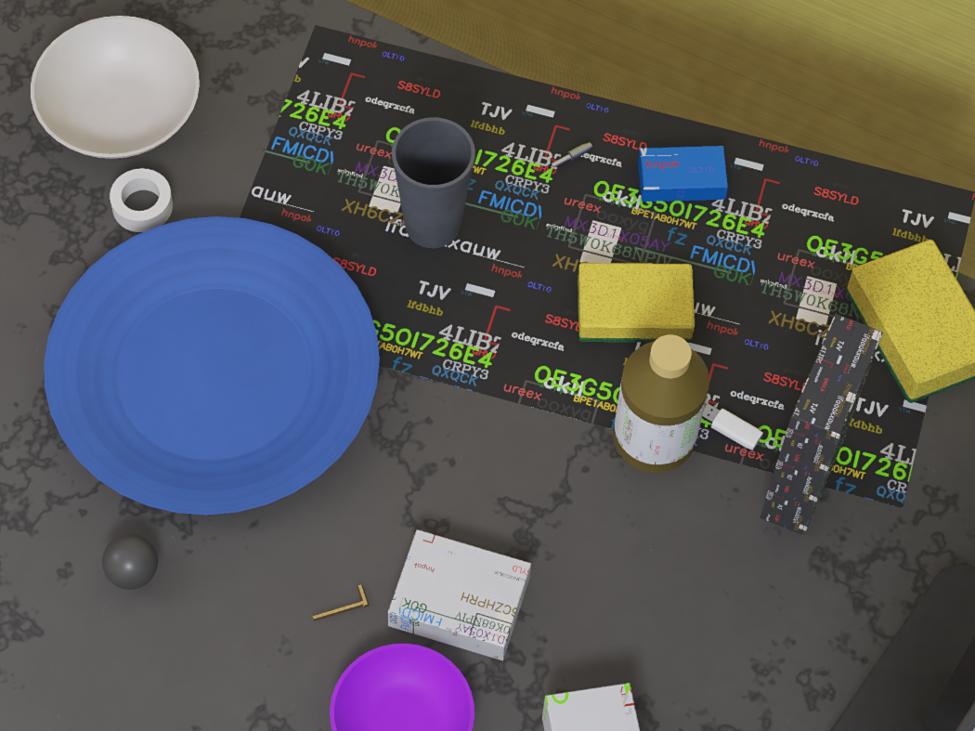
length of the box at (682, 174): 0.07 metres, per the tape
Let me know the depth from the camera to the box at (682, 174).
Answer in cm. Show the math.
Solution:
Physical size = 7.0 cm (as stated)
Edges: (640, 175), (725, 172)
Apparent size = √((725 - 640)² + (175 - 172)²) = 85 px
Focal length ≈ 2430 px
Depth = focal length × physical size / apparent size = 2430 × 7.0 / 85 = 200.1 cm
